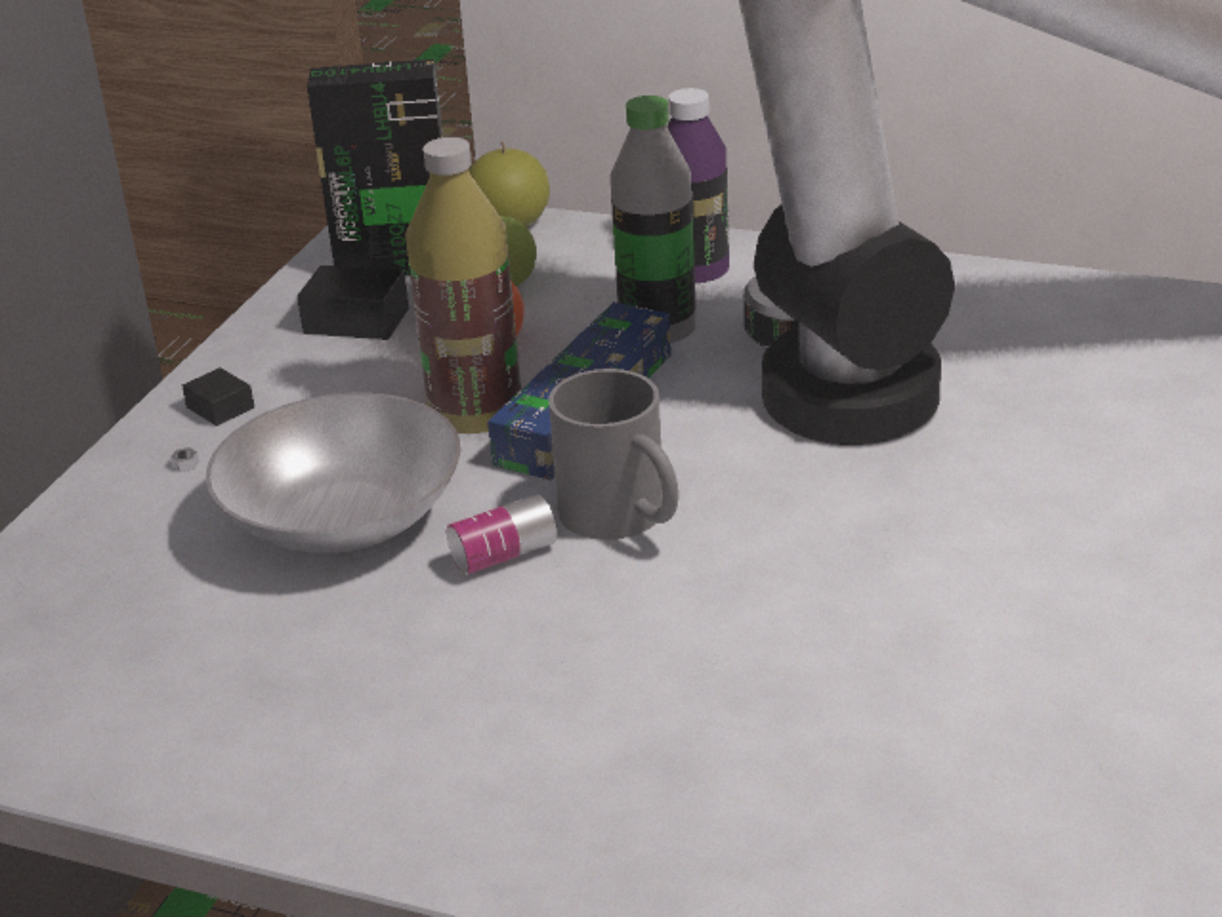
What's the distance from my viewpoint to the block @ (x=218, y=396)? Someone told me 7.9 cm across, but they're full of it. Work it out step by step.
Actual span ≈ 4.4 cm
Edge pixels: (190, 409), (245, 383)
Span in pixels = √((245 − 190)² + (409 − 383)²) = 61 px
Focal length ≈ 1920 px
Depth = focal length × actual span / span in pixels = 1920 × 4.4 / 61 = 138.5 cm
